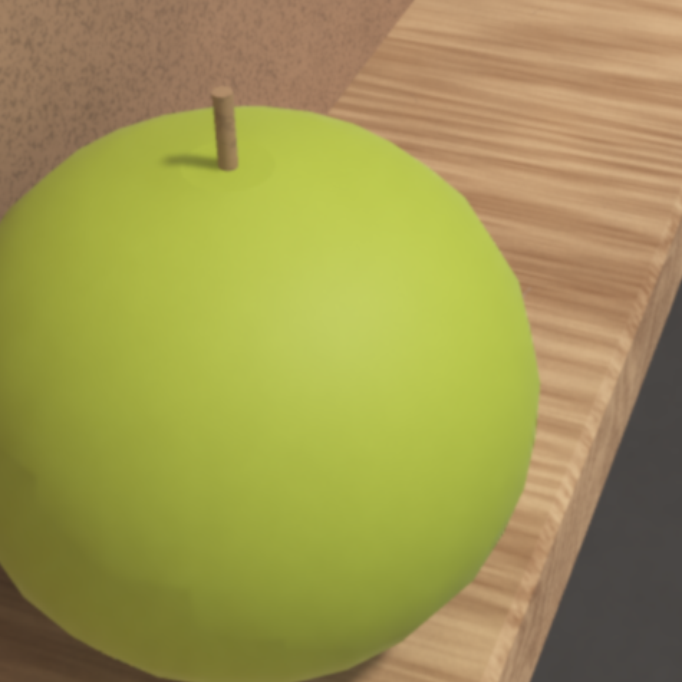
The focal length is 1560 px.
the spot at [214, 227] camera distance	18.5 centimetres
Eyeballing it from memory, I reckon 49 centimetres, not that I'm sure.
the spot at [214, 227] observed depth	18.5 centimetres
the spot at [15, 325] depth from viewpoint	18.7 centimetres
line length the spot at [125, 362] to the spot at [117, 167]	3 centimetres
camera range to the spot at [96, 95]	24.5 centimetres
